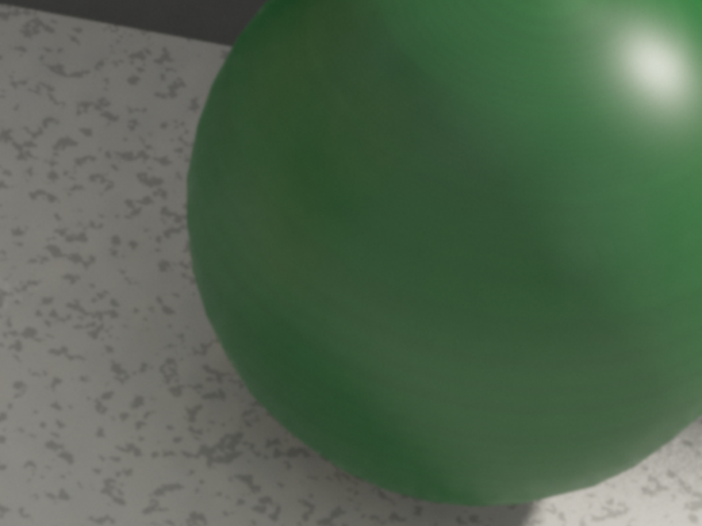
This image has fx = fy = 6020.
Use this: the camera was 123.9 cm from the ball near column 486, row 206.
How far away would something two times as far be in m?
2.478 m

